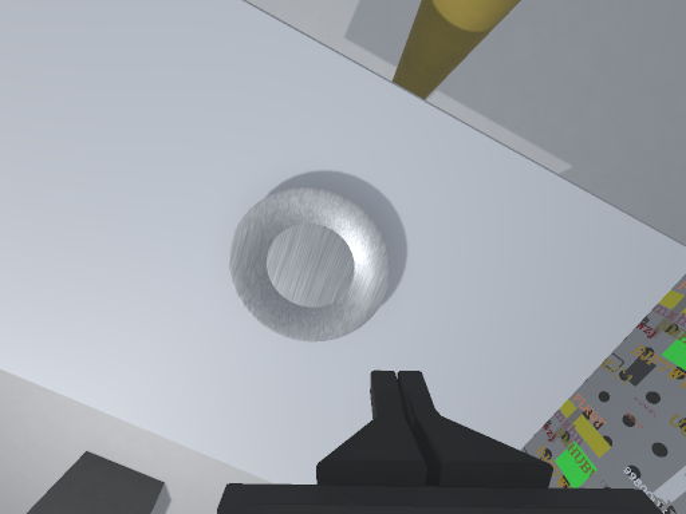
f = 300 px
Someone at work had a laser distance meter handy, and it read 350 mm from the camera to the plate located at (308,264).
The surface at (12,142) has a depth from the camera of 333 mm.
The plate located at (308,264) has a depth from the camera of 350 mm.
